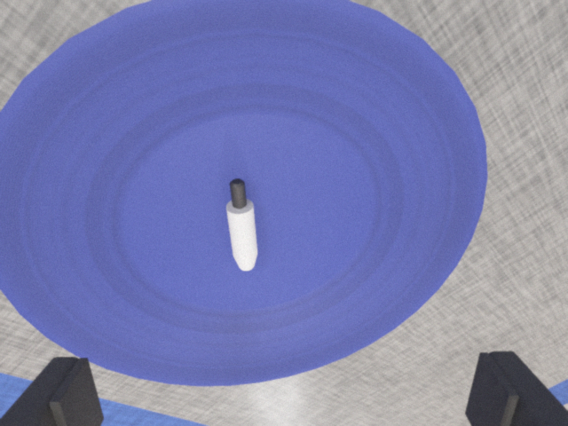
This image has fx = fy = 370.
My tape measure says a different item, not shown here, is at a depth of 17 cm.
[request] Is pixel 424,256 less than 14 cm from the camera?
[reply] Nope
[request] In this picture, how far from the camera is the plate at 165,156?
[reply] About 12.7 cm
